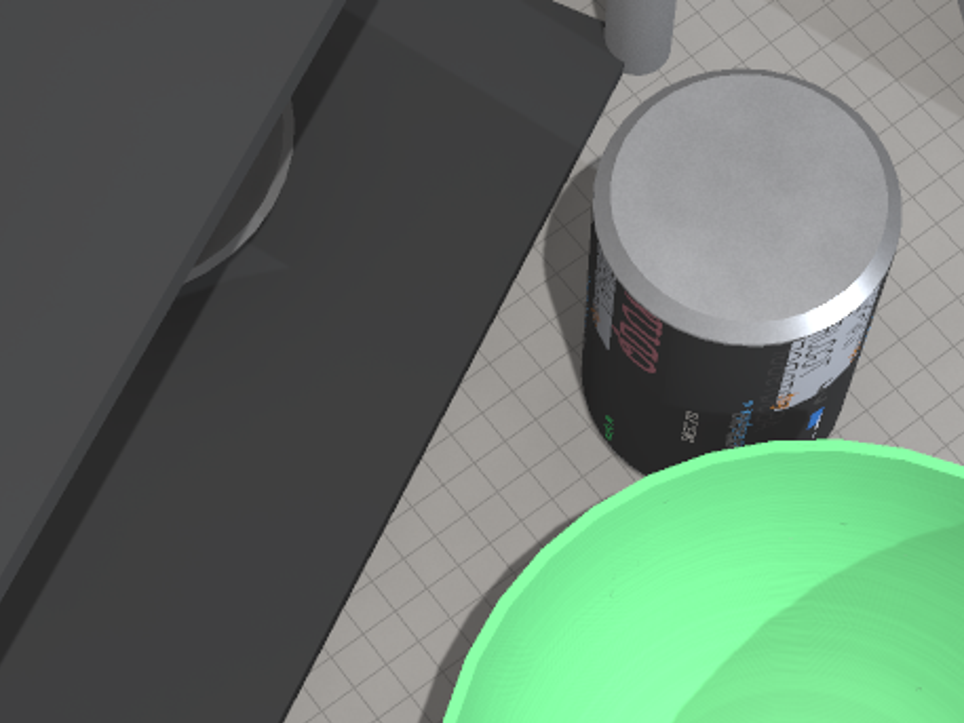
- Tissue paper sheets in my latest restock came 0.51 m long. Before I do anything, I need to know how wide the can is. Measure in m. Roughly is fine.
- approx. 0.07 m
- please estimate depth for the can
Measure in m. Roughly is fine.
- approx. 0.55 m
